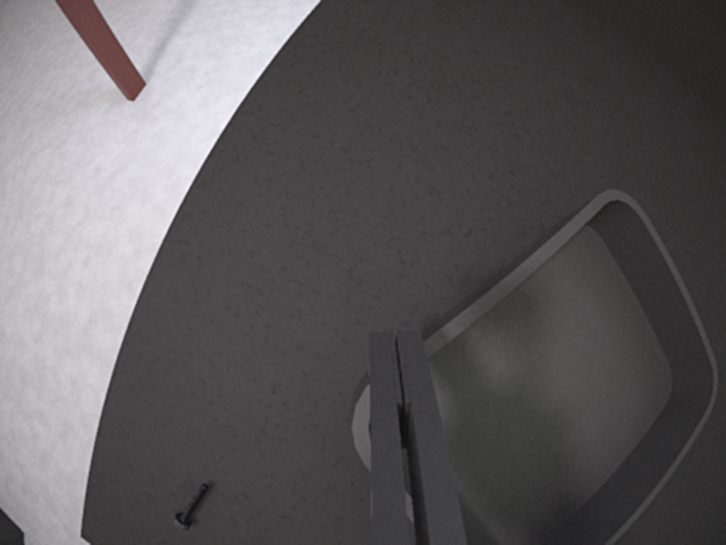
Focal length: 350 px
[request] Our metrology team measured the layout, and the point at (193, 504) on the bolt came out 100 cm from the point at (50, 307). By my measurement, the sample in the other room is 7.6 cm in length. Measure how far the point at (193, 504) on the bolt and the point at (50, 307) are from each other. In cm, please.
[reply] It comes to 100 cm.
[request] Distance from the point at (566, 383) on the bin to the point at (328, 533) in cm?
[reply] Straight line: 17.1 cm.
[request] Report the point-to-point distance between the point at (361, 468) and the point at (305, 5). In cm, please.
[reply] Straight line: 136.9 cm.
